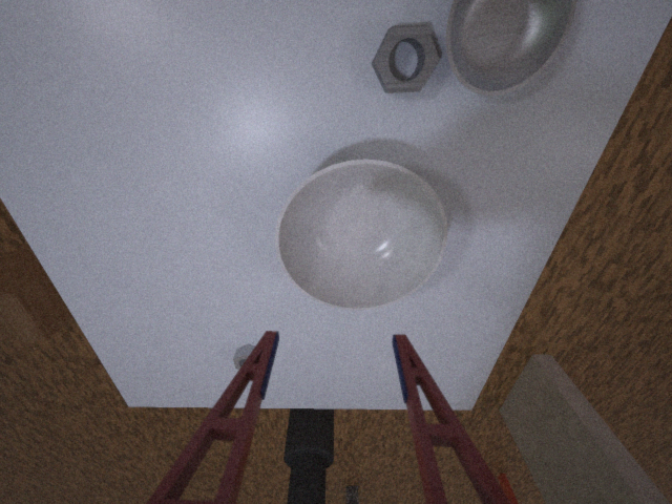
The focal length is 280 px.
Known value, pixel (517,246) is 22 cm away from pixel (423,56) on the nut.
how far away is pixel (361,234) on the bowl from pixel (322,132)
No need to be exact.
11 cm
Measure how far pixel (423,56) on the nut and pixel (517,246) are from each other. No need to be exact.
22 cm
